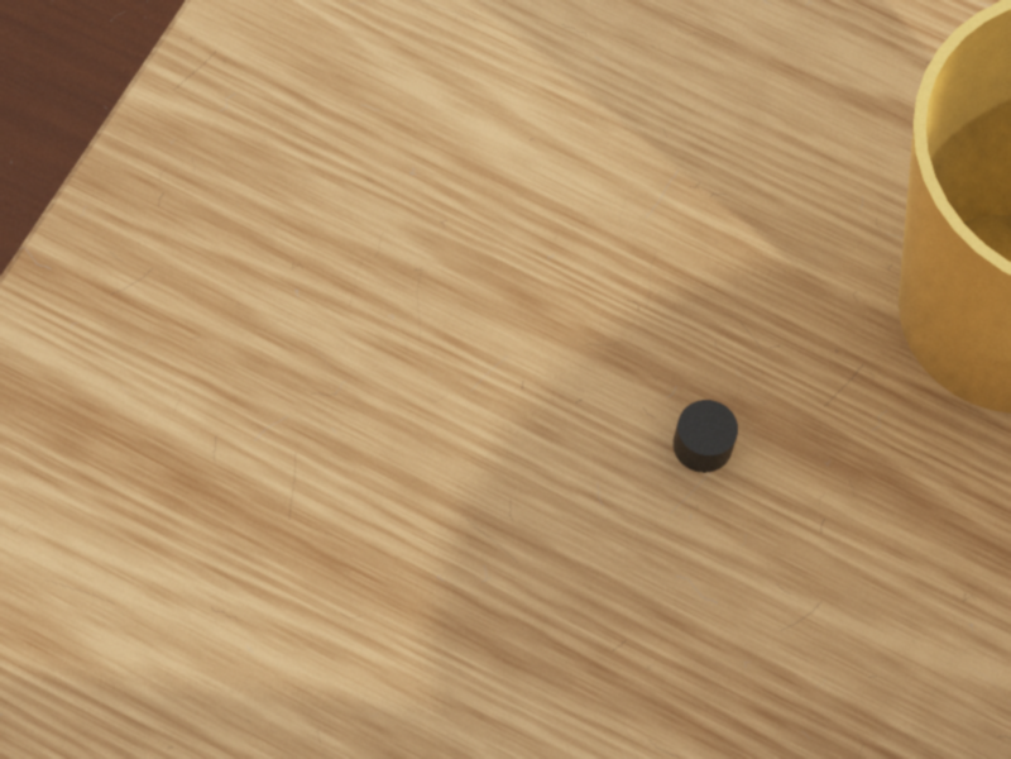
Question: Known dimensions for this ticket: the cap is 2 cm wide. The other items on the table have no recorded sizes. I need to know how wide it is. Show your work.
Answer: True size: about 2.0 cm (from the question)
So the width is 2.0 cm.
